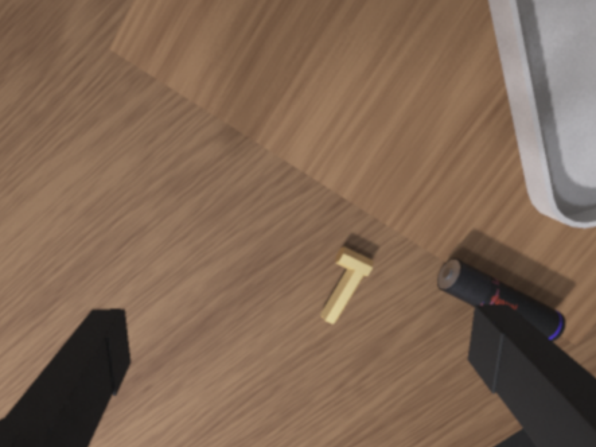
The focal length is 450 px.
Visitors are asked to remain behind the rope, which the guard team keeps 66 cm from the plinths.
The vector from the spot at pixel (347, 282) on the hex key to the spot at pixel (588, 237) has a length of 13 cm.
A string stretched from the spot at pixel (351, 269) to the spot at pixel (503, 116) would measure 11 cm.
